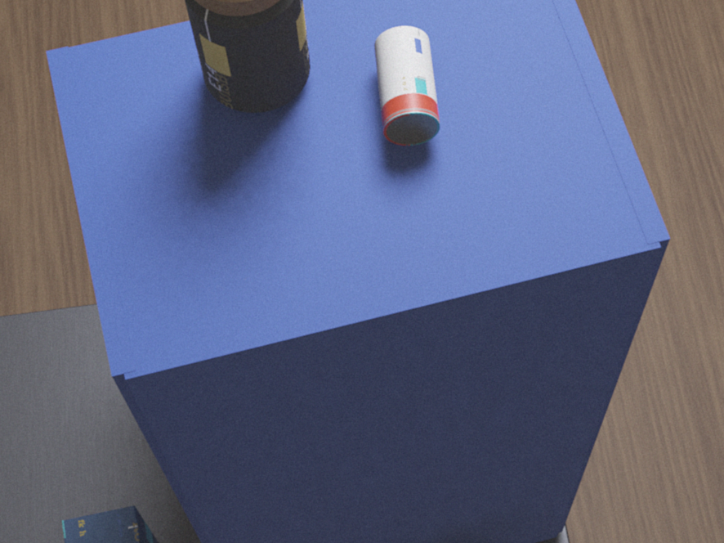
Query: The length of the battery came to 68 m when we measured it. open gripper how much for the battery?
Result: About 32 millimetres
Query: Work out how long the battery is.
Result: Roughly 68 millimetres. The 68 m figure must have the wrong number or unit.
